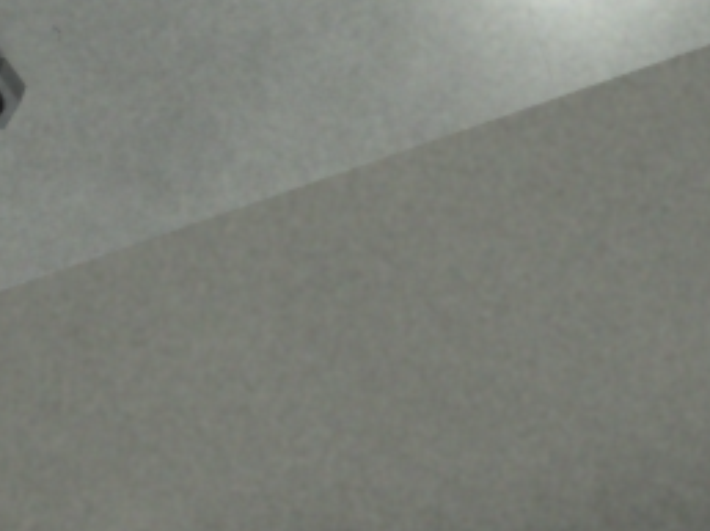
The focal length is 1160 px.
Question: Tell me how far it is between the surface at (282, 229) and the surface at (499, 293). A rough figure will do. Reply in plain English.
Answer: I get 5 centimeters.

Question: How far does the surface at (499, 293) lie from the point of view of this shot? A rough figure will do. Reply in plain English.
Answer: Its depth is about 27 centimeters.

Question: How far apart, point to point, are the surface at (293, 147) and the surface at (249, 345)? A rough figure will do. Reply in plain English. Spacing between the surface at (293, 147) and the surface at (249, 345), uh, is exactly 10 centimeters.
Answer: The answer is 10 centimeters.

